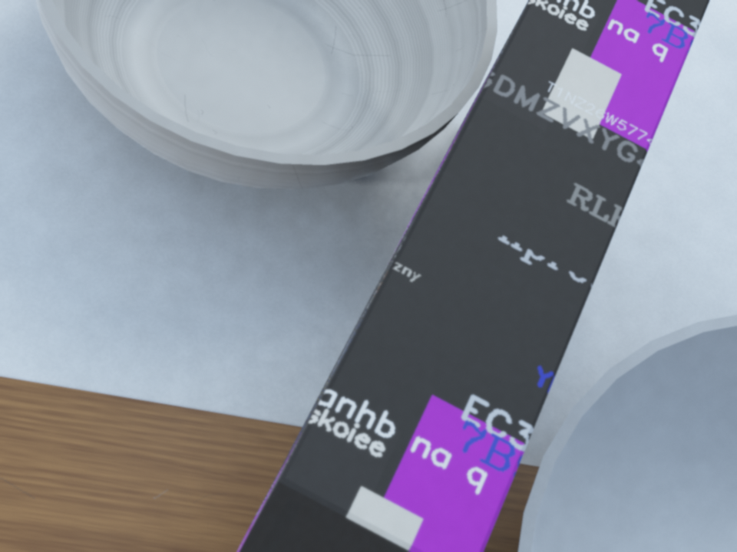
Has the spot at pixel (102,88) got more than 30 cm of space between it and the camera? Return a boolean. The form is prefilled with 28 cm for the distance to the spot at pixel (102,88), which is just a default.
True

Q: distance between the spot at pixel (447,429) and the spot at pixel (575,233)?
~5.8 cm

